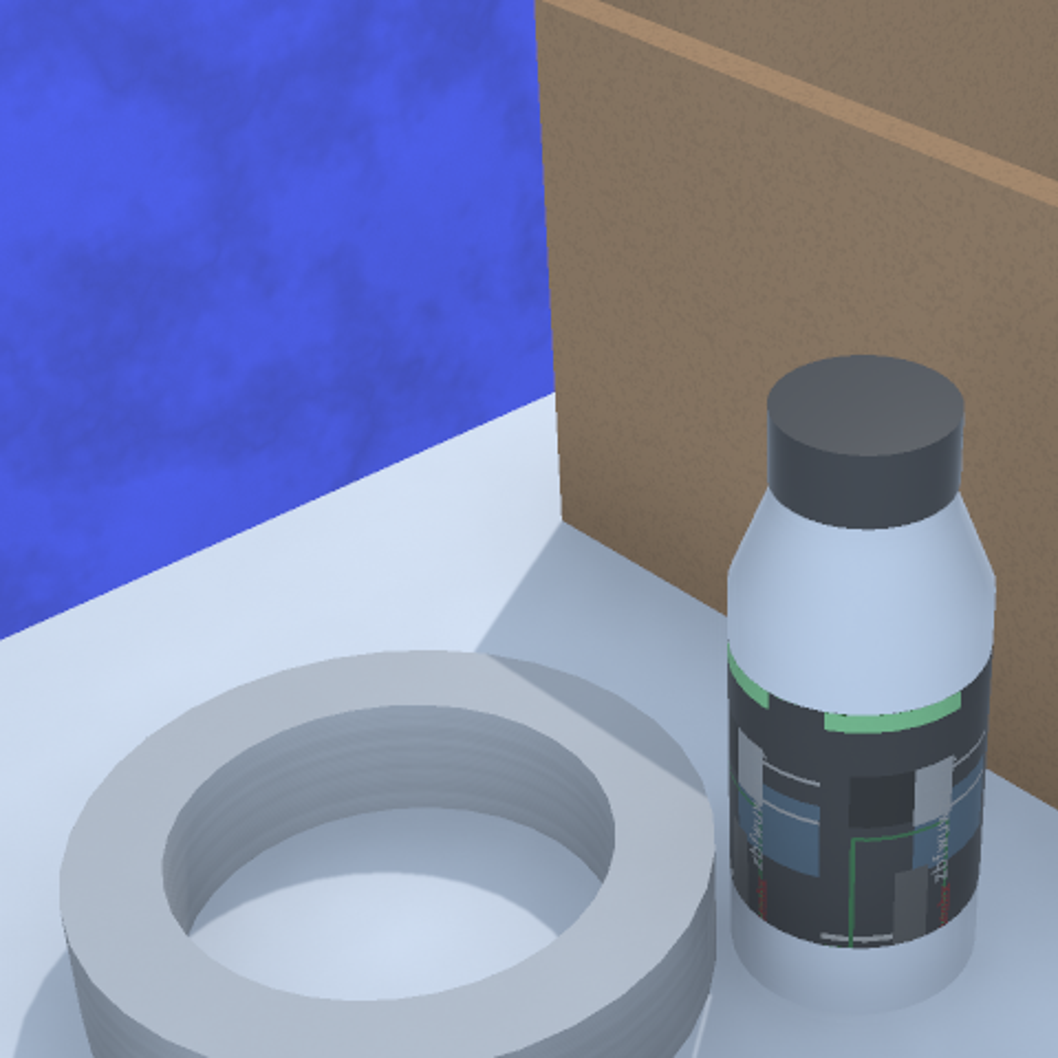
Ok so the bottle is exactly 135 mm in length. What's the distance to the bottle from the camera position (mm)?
475 mm from the camera.
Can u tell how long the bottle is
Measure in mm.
From what you told me, 135 mm.
